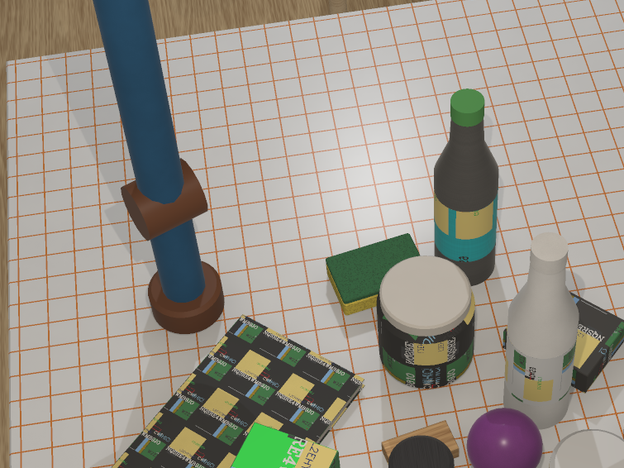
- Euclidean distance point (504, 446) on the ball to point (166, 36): 1.57 meters
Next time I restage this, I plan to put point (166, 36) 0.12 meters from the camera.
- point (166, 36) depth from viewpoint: 2.68 meters
